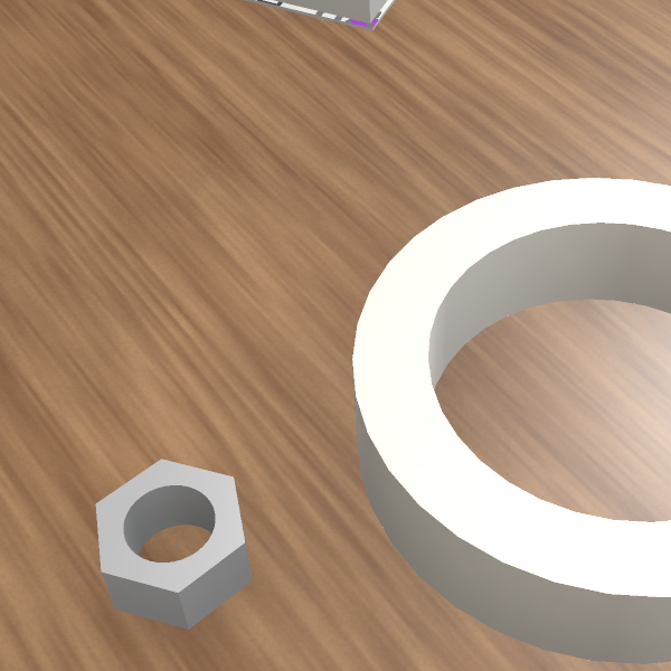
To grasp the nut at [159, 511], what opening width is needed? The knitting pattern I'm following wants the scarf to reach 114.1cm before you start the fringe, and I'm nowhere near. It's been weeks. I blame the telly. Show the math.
Depth ≈ 21.8 cm
Opposite edges: (99, 557), (242, 532)
Apparent size = √((242 − 99)² + (557 − 532)²) = 145 px
Focal length ≈ 1210 px
Real size = depth × apparent size ÷ focal length = 21.8 × 145 ÷ 1210 = 2.6 cm
